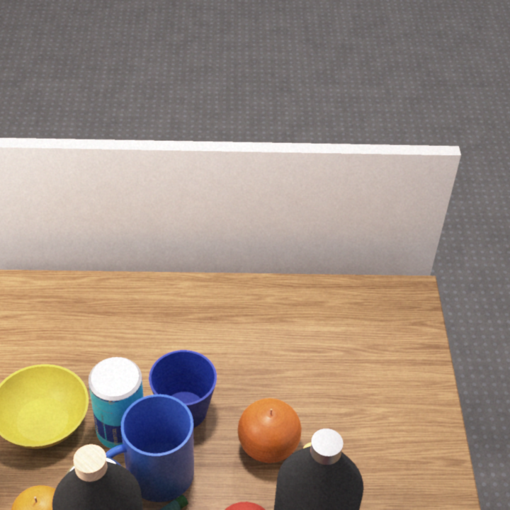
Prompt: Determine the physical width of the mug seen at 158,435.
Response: 9.7 cm

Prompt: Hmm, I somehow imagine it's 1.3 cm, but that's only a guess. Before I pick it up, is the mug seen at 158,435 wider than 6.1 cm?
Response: Yes

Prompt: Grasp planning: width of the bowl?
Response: 12.2 cm

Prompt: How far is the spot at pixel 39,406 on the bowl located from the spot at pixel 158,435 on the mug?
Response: 17.5 cm

